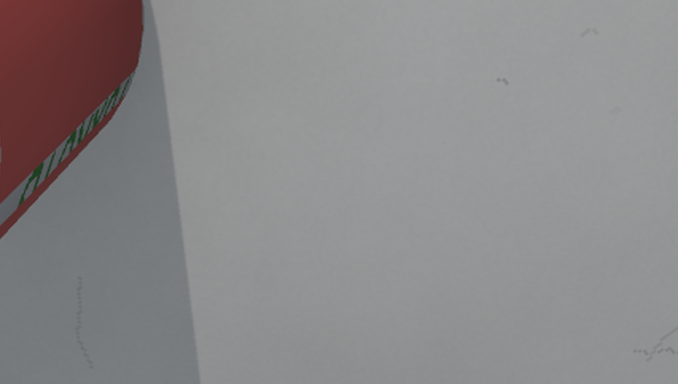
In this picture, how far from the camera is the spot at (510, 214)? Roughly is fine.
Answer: About 0.13 m.
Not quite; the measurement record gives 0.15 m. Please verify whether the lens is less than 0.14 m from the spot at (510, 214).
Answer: No.
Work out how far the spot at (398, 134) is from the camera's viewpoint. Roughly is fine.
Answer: About 0.15 m.
